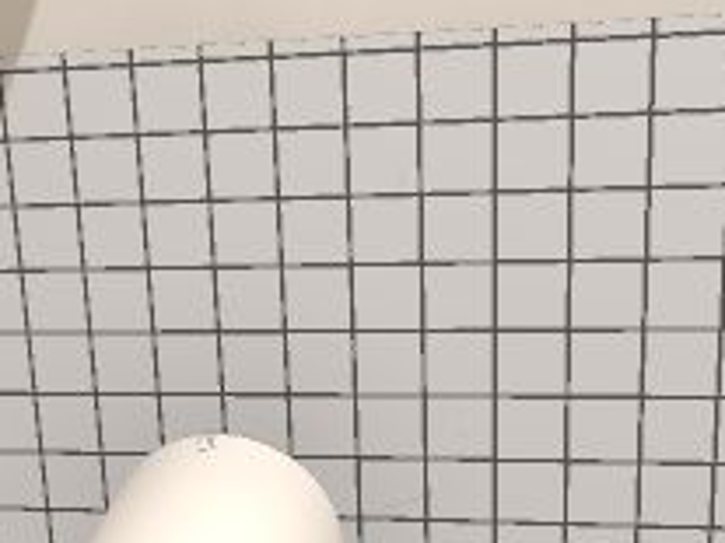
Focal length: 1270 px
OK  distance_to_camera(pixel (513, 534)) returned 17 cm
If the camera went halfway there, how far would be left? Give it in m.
0.085 m

